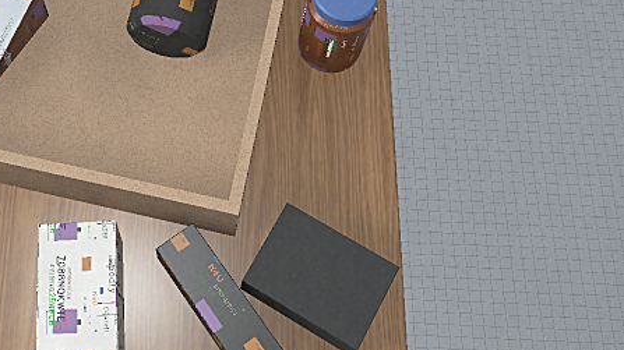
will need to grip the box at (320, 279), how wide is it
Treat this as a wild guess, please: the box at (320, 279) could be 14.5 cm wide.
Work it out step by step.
Distance ≈ 75.7 cm
Edges: (262, 246), (376, 312)
Size in the image = √((376 − 262)² + (312 − 246)²) = 132 px
Focal length ≈ 890 px
Actual size = distance × size in the image / focal length = 75.7 × 132 / 890 = 11.2 cm
